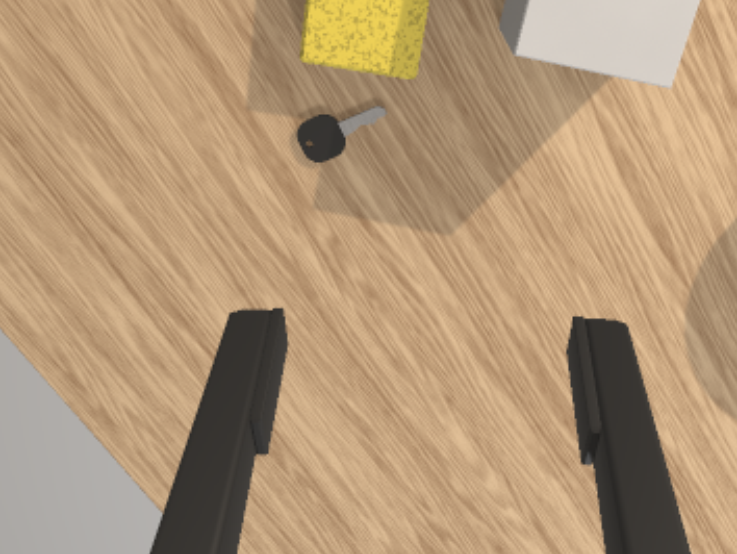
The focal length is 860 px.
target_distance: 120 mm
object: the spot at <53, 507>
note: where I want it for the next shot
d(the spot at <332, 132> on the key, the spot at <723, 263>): 234 mm
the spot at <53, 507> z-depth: 1488 mm
